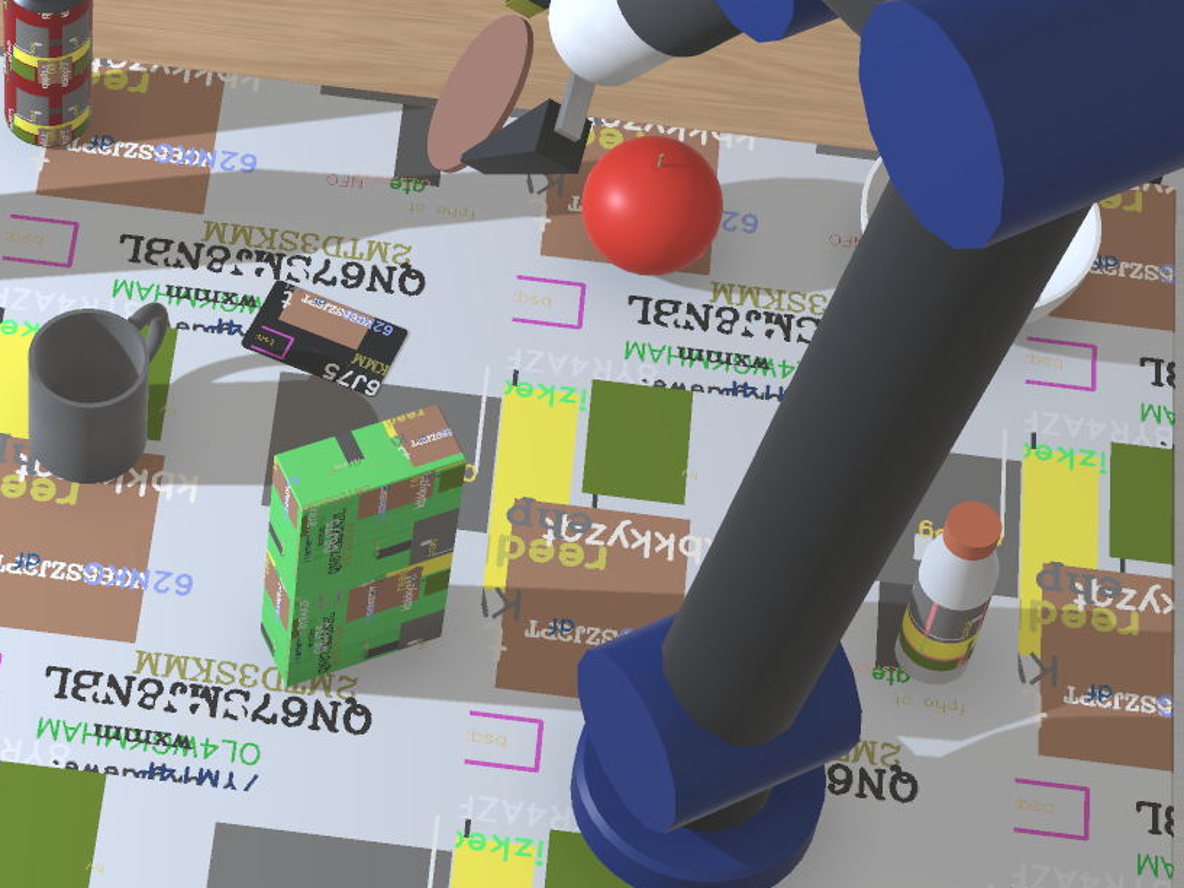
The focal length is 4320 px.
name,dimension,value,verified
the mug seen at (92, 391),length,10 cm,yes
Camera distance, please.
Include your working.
Real size ≈ 10.0 cm (your figure)
Edge pixels: (97, 309), (97, 483)
Size in pixels = 483 - 309 = 174 px
Depth = focal length · real size / size in pixels = 4320 · 10.0 / 174 = 248.3 cm
